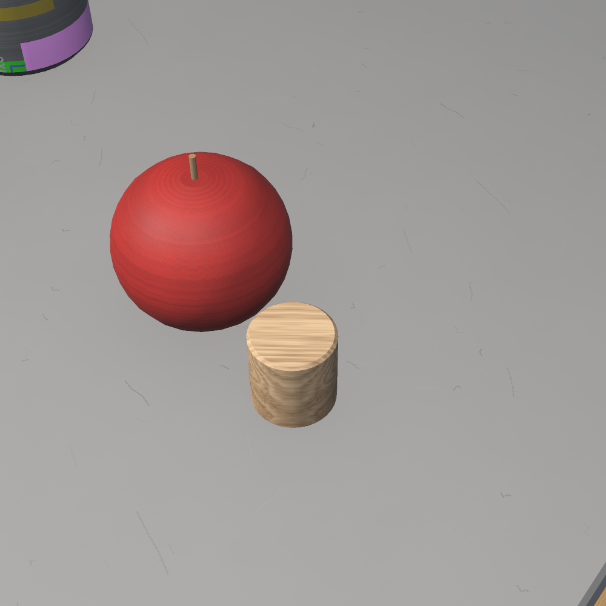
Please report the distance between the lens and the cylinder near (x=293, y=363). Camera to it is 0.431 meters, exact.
0.431 meters

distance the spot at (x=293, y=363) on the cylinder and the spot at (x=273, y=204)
0.079 meters

